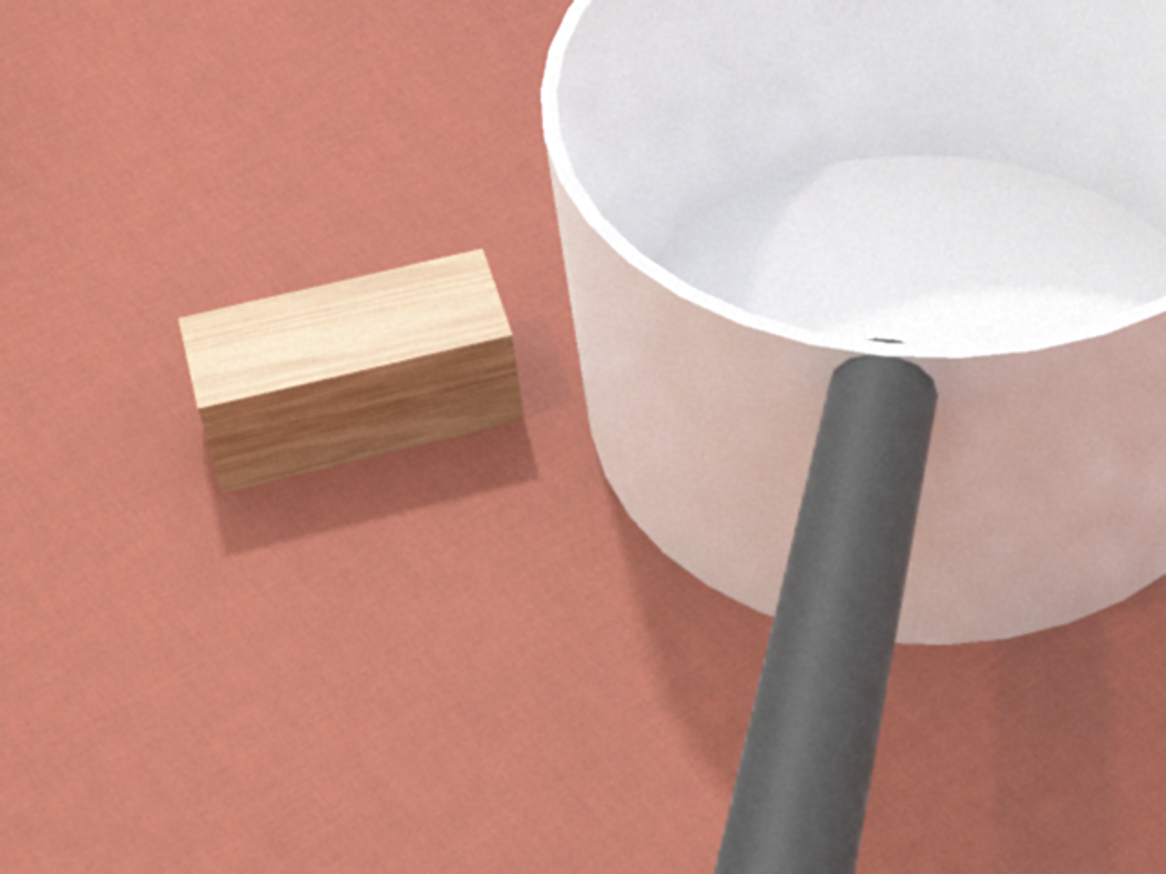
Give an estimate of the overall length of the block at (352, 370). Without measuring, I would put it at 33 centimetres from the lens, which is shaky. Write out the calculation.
Distance from the camera: about 57.7 cm
Edges: (199, 405), (510, 334)
Size in the image = sqrt((510 - 199)^2 + (405 - 334)^2) = 319 px
Focal length: about 2480 px
Physical size = distance from the camera * size in the image / focal length = 57.7 * 319 / 2480 = 7.4 cm
